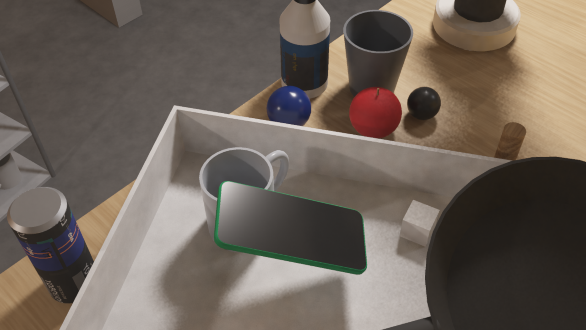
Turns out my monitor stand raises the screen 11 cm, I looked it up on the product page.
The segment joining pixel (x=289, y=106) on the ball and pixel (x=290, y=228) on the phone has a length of 21 cm.
